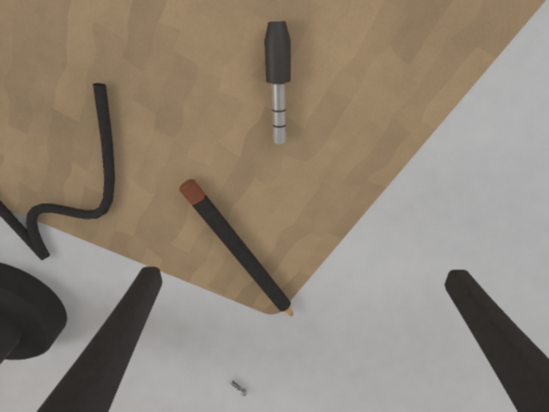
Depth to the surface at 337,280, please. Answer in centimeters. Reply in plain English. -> It's about 21.9 cm away.
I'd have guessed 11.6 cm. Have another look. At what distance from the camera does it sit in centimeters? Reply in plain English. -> Looks like 21.9 cm.
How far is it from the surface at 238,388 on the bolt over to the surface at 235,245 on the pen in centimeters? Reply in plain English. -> They're about 17 cm apart.
